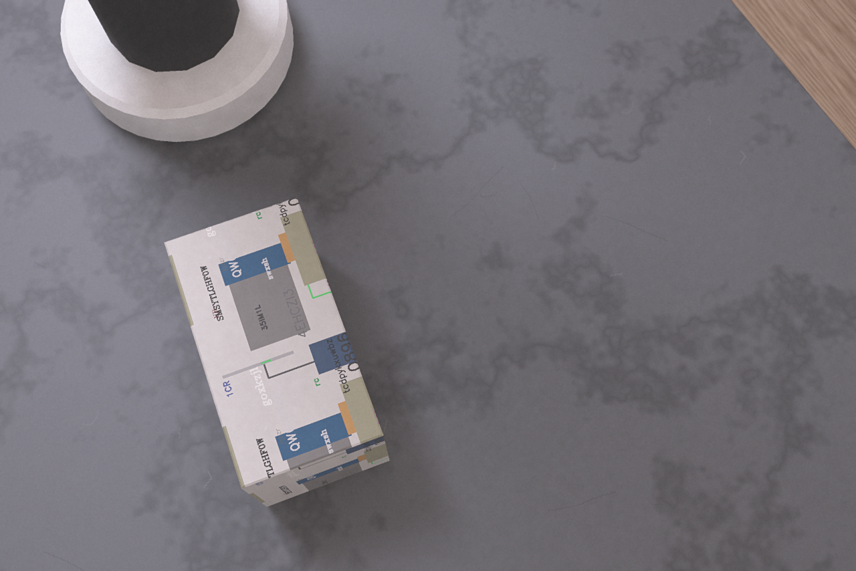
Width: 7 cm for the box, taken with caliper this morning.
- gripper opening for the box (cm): 7
